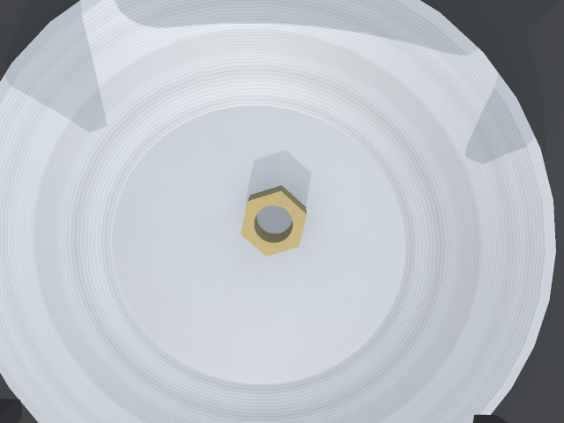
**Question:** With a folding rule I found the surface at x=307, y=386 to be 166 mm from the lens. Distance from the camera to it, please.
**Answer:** 166 mm.

